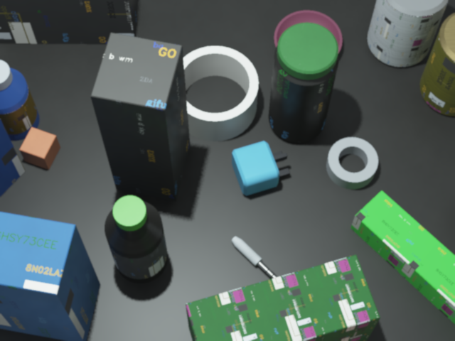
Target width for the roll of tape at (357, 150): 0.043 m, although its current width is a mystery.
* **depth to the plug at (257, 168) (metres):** 0.931
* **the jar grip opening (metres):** 0.062
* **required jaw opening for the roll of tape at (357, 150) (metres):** 0.053
